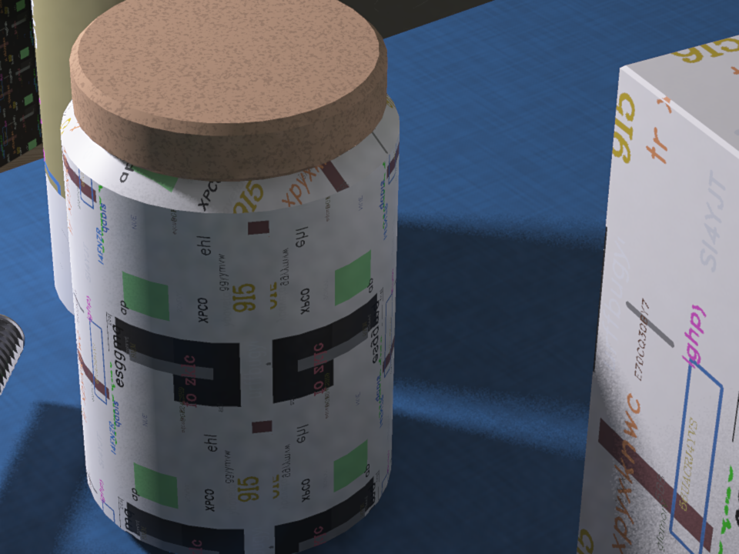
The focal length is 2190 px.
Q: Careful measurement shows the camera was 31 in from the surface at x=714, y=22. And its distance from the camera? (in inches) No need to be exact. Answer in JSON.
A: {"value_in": 31}
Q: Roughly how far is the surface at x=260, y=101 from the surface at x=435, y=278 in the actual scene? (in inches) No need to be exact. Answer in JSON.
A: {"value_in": 7}
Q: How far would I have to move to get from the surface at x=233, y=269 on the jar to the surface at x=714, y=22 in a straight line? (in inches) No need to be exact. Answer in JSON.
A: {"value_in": 14}
